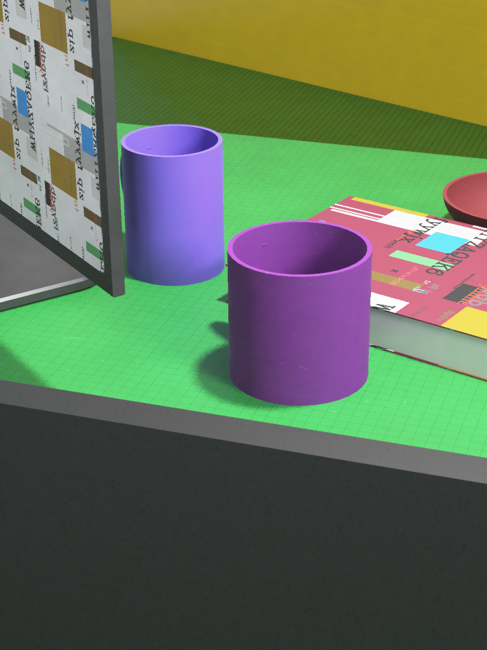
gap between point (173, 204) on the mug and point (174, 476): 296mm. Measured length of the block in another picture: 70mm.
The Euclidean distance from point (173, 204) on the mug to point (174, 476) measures 296mm.
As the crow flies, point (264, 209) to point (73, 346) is 206mm.
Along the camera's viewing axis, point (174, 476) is 468mm out.
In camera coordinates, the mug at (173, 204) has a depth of 741mm.
